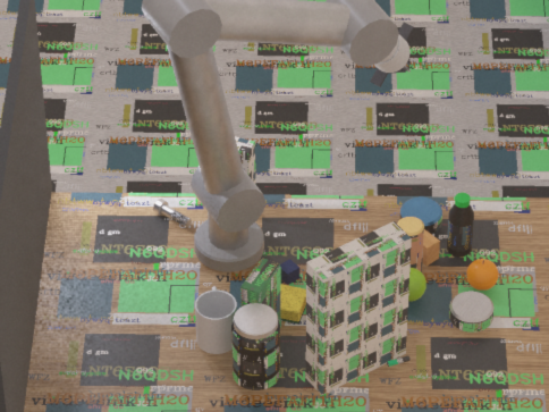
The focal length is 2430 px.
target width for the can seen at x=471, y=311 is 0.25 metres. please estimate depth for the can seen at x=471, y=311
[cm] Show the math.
True span ≈ 8.3 cm
Opposite edges: (449, 312), (492, 312)
Span in the image = 492 - 449 = 43 px
Distance = focal length · true span / span in the image = 2430 · 8.3 / 43 = 469.0 cm
